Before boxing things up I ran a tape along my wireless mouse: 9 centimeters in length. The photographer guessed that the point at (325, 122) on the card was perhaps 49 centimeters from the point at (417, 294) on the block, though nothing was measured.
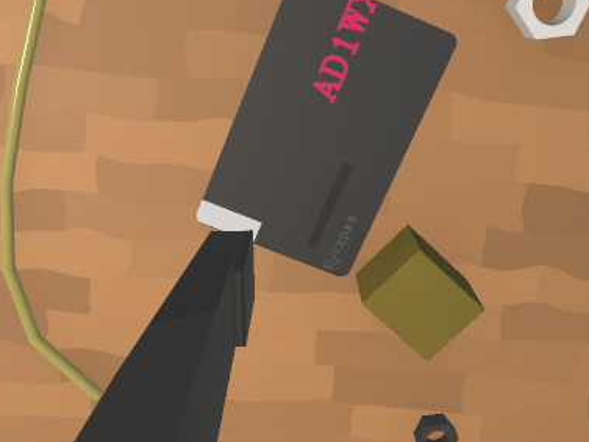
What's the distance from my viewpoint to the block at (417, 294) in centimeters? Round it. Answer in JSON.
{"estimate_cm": 21}
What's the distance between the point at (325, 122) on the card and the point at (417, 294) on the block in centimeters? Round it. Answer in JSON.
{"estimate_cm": 6}
